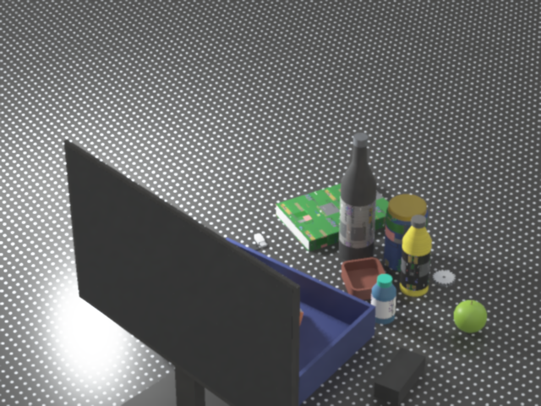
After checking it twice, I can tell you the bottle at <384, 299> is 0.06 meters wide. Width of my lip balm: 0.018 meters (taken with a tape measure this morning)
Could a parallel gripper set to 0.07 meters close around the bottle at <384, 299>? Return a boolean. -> True
